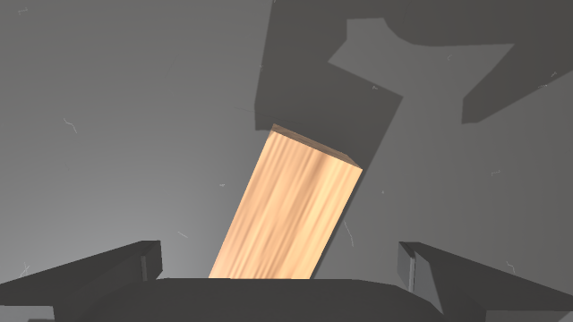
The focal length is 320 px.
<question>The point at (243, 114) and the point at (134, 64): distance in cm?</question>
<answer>Around 7 cm</answer>
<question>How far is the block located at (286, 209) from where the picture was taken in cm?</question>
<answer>Around 16.8 cm</answer>
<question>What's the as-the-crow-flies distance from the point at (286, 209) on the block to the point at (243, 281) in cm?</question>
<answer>Around 9.9 cm</answer>
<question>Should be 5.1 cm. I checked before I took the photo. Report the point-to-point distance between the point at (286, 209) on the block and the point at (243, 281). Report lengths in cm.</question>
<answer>5.1 cm</answer>
